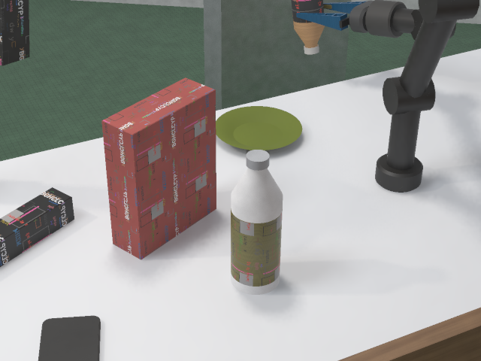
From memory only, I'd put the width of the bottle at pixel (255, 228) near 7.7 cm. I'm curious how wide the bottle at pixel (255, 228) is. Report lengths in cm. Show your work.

Distance from the camera ≈ 117.1 cm
Opposite edges: (231, 222), (281, 222)
Span in pixels = 281 - 231 = 50 px
Focal length ≈ 890 px
Real span = distance from the camera · span in pixels / focal length = 117.1 · 50 / 890 = 6.6 cm
